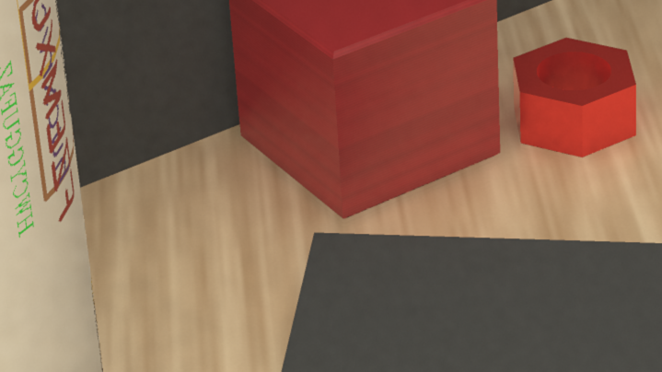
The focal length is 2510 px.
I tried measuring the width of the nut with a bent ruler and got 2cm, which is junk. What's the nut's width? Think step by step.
Distance from the camera ≈ 55.0 cm
Edge pixels: (514, 97), (635, 97)
Span in the image = 635 - 514 = 121 px
Actual span = distance from the camera * span in the image / focal length = 55.0 * 121 / 2510 = 2.7 cm
